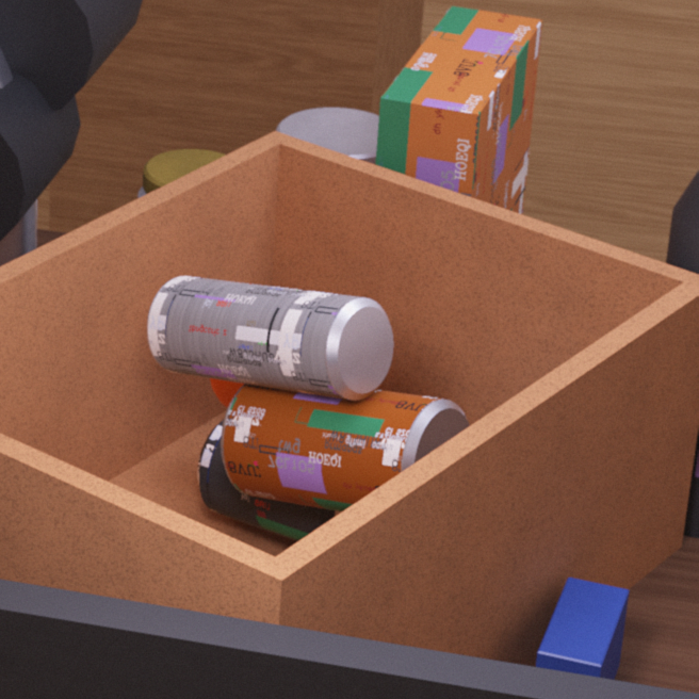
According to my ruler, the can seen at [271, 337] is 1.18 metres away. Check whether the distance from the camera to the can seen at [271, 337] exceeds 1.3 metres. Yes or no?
No.

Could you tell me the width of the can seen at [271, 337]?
0.04 metres.

